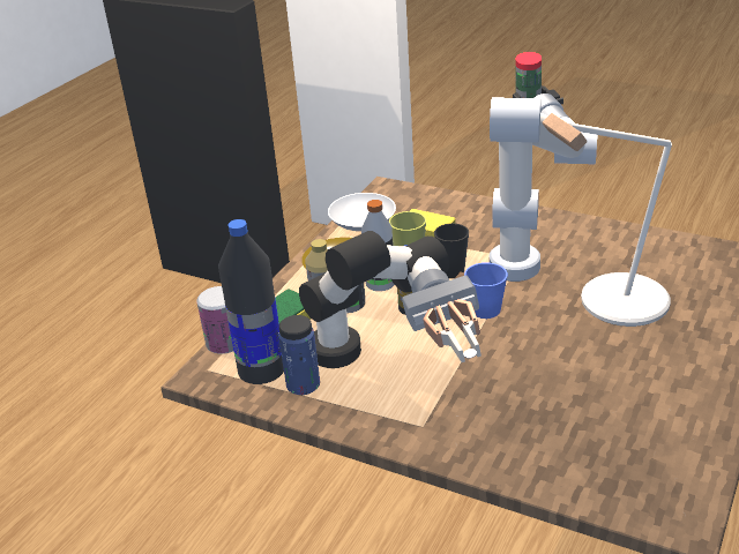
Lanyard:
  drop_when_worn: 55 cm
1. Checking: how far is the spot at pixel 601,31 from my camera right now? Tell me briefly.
521 cm from the camera.
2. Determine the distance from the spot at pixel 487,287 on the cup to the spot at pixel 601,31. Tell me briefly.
Just about 383 cm.
